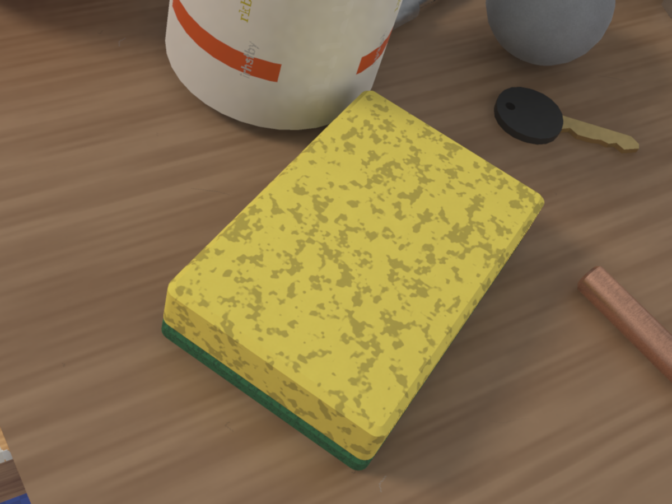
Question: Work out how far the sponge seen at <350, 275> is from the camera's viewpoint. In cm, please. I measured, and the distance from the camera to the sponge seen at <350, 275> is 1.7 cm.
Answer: That 1.7 cm doesn't fit this picture. I'd estimate 27.1 cm.

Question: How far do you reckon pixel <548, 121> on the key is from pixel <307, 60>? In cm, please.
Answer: I get 11 cm.

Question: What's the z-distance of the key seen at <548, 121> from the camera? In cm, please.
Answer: Close to 36.3 cm.

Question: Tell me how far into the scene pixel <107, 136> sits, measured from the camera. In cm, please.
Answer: About 31.3 cm from the camera.

